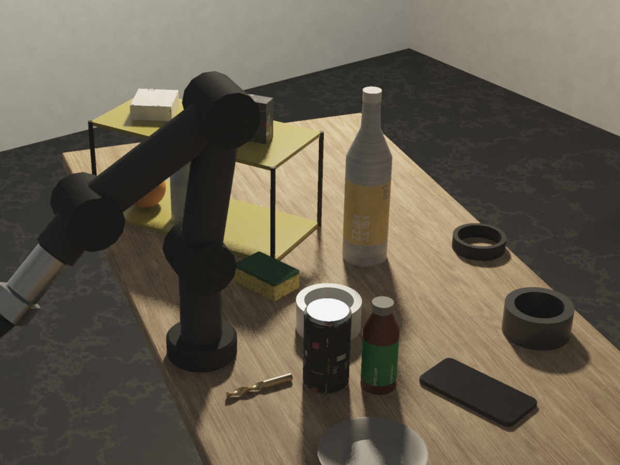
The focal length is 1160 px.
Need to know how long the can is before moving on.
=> ~0.13 metres
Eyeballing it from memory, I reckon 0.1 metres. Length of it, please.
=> ~0.13 metres
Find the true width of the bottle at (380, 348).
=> ~0.05 metres
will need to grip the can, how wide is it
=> ~0.07 metres
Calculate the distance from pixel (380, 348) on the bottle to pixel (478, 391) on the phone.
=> ~0.16 metres
